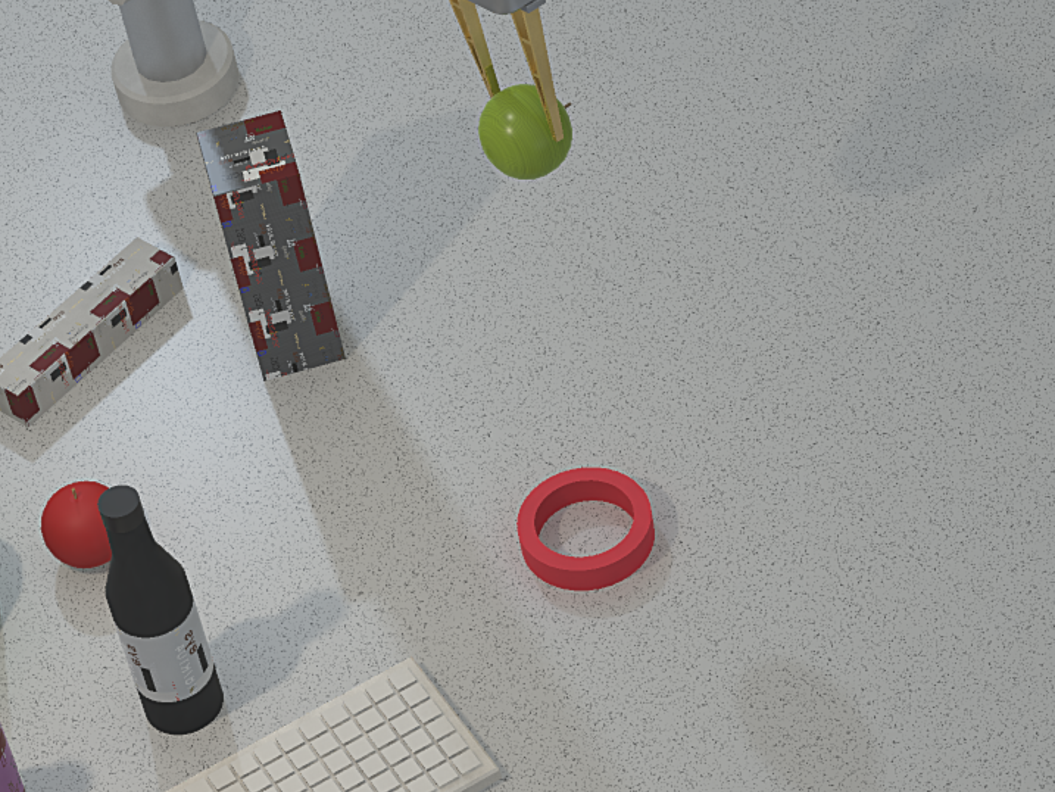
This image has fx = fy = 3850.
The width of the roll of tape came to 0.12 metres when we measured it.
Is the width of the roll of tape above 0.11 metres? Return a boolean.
True
